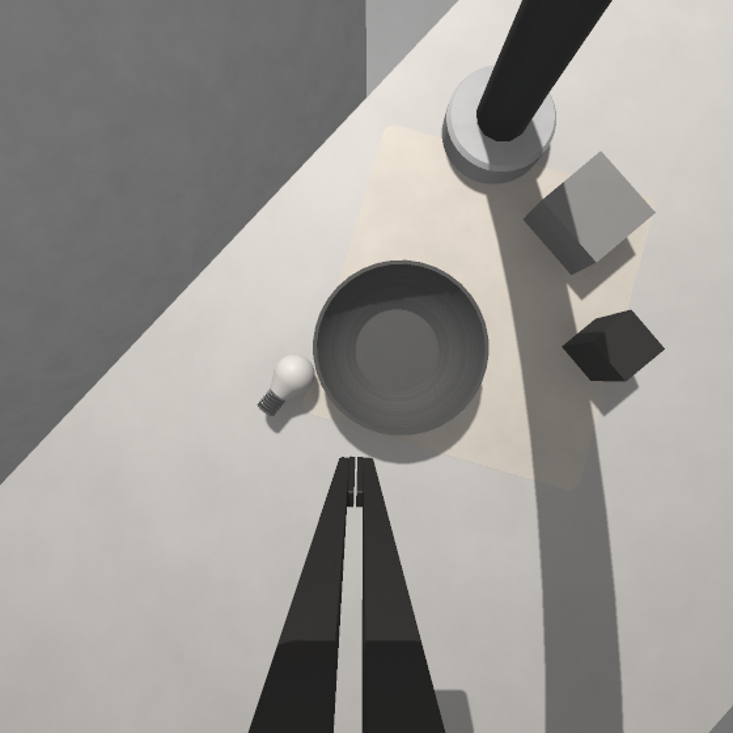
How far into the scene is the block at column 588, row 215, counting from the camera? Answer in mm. Around 248 millimeters
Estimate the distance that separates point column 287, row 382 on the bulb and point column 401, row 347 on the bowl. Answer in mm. Around 98 millimeters
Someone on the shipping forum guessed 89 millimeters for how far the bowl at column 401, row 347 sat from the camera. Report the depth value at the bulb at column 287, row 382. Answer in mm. Around 245 millimeters
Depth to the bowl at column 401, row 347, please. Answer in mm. Around 273 millimeters
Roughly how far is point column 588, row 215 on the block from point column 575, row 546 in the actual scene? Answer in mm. Around 268 millimeters
